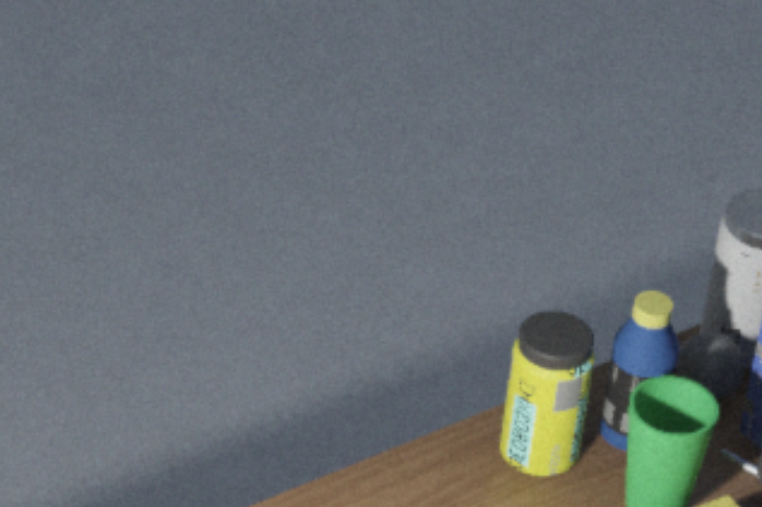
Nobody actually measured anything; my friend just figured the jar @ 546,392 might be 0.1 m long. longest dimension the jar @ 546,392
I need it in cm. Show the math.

Distance: about 247.7 cm
Edges: (536, 475), (559, 311)
Apparent size = sqrt((559 - 536)^2 + (475 - 311)^2) = 166 px
Focal length: about 3180 px
Real size = distance * apparent size / focal length = 247.7 * 166 / 3180 = 12.9 cm
